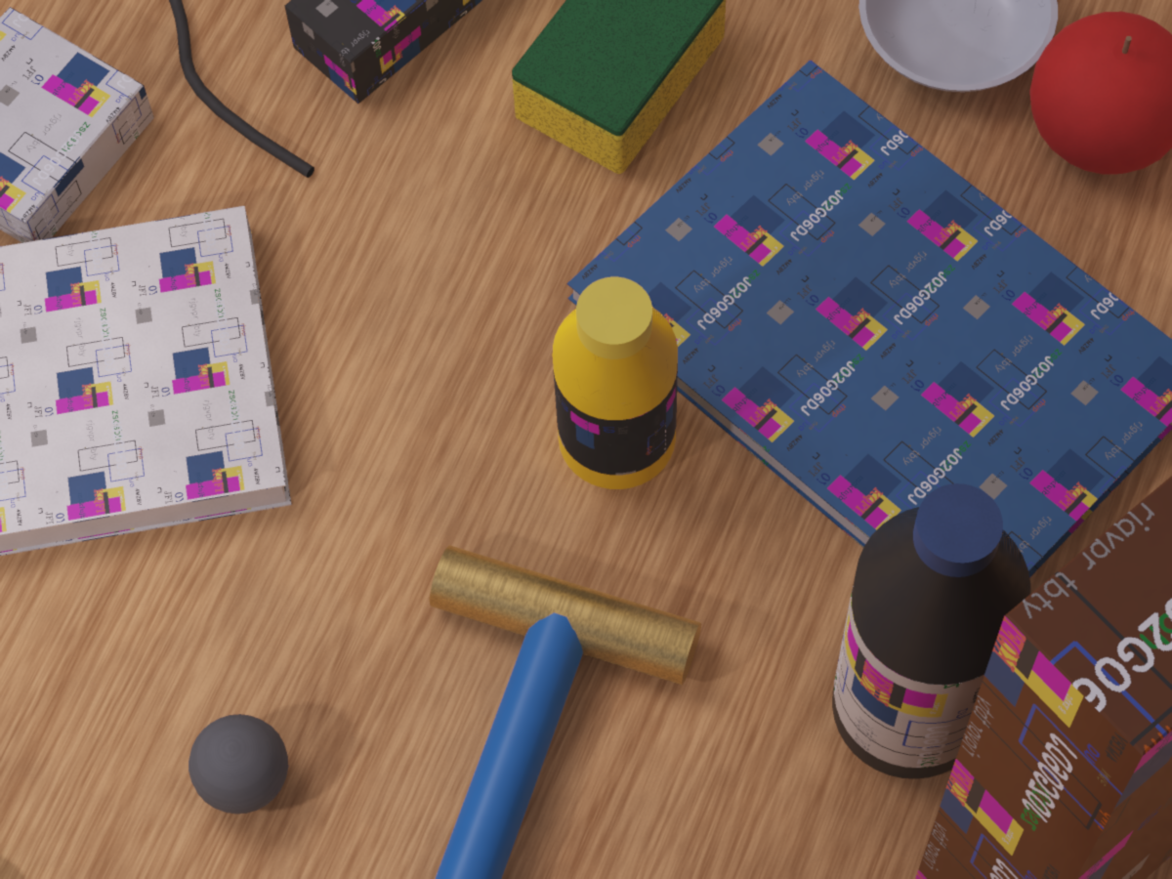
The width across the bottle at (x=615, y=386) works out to 0.05 metres.
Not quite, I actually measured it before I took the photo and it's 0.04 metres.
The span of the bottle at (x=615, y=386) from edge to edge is 0.04 metres.
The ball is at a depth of 0.84 metres.
